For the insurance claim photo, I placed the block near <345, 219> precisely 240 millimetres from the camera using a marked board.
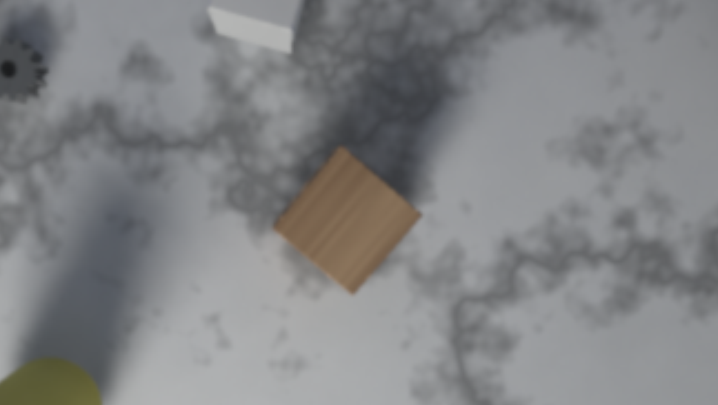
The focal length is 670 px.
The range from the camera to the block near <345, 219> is 240 millimetres.
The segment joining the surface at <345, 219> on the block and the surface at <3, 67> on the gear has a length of 147 millimetres.
